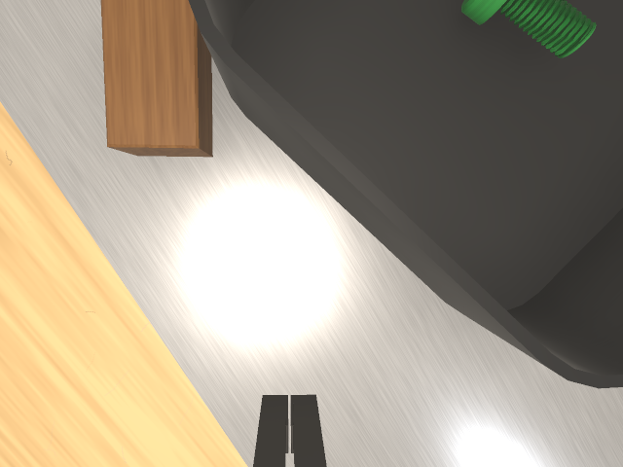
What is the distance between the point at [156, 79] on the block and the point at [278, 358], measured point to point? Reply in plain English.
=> I'd say 140 mm.
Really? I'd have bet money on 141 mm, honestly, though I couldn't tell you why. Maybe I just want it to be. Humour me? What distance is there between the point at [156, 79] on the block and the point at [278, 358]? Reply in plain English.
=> I get 140 mm.
